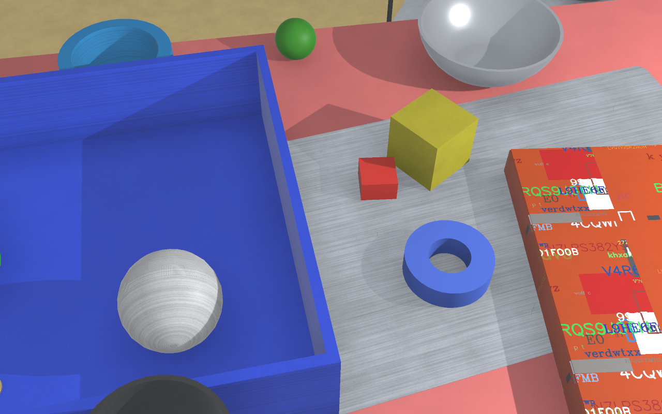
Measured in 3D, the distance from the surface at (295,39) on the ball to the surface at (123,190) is 21.6 cm.
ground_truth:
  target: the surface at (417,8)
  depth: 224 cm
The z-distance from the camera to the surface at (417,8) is 224 cm.
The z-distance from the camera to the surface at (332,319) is 52.6 cm.
